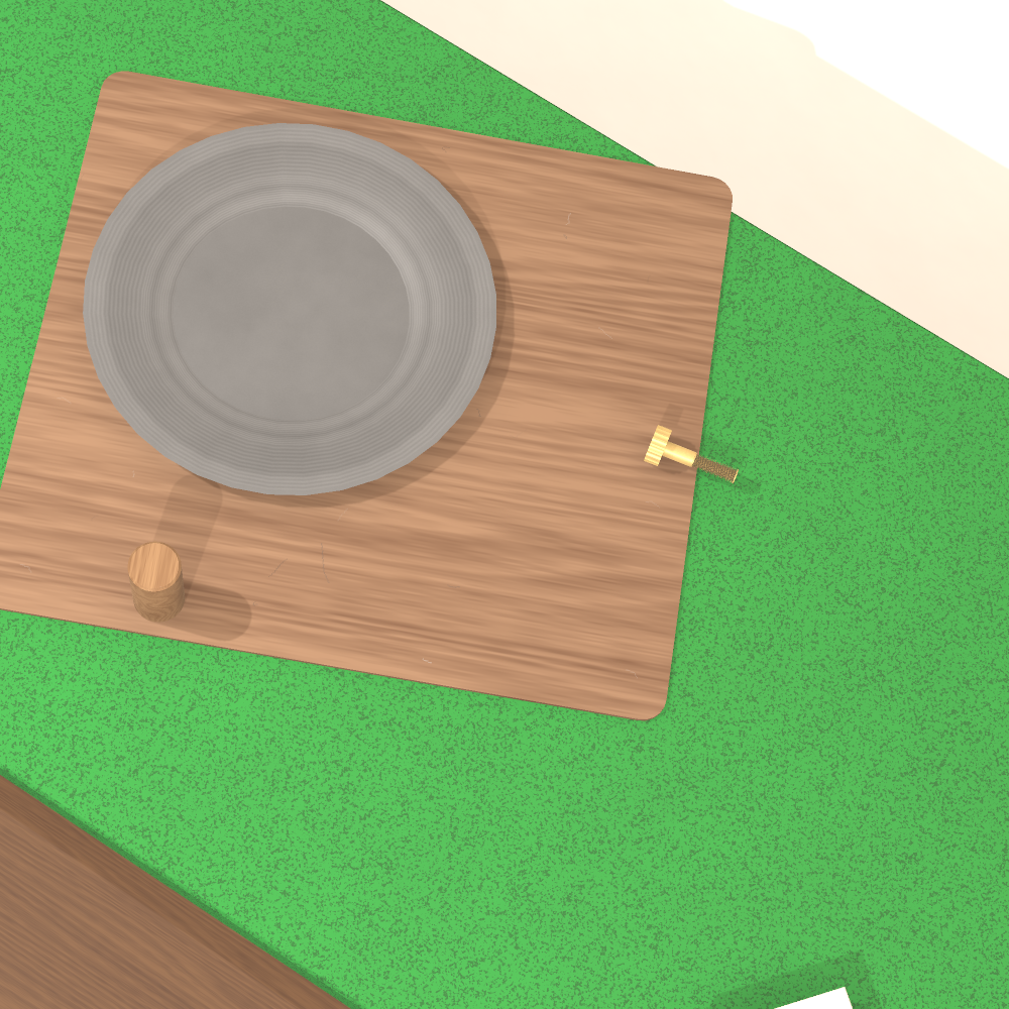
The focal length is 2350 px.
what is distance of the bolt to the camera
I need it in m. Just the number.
1.44

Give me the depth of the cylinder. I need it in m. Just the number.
1.34

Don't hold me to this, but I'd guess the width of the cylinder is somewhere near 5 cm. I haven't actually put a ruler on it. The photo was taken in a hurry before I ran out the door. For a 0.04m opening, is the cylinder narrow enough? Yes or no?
Yes

